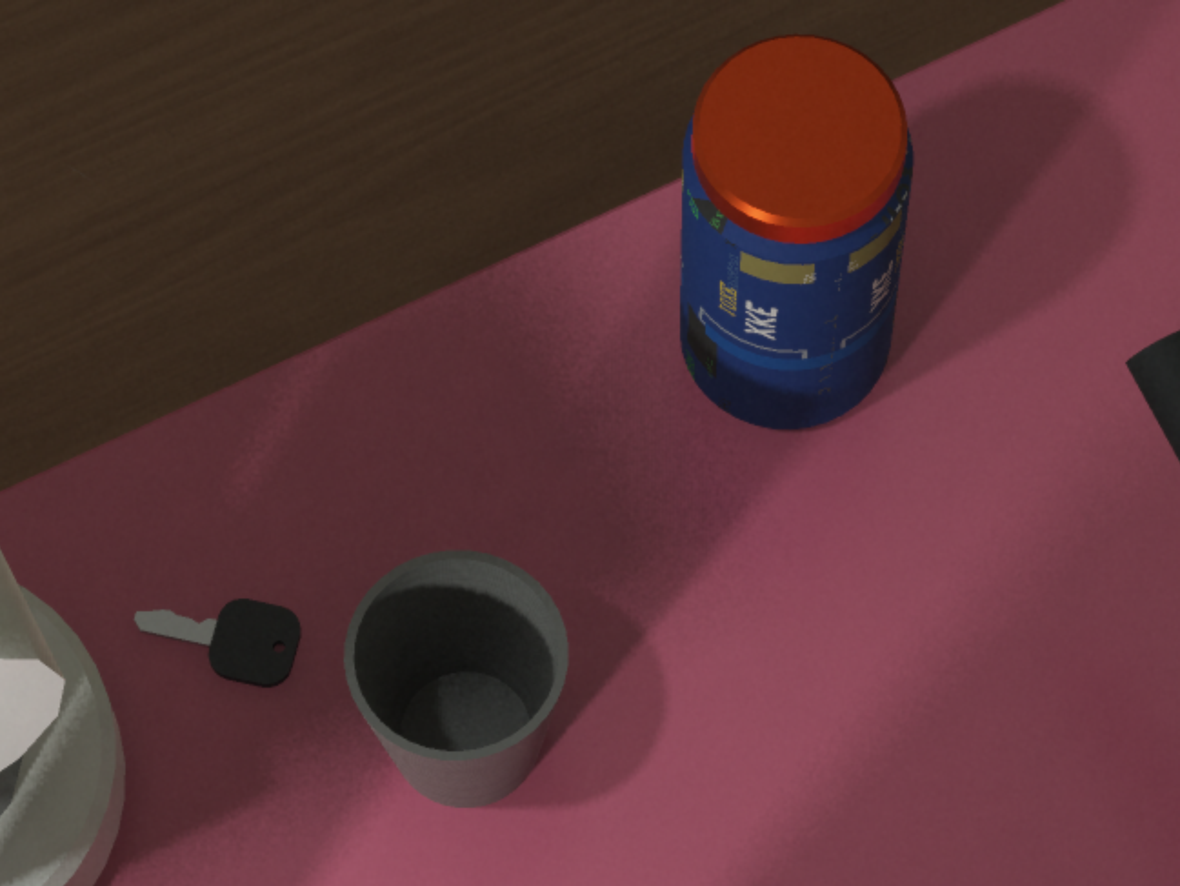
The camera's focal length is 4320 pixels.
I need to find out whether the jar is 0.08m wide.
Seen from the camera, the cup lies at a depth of 1.39m.
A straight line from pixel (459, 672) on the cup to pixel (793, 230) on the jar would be 0.2m long.
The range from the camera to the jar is 1.28m.
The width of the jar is 0.07m.
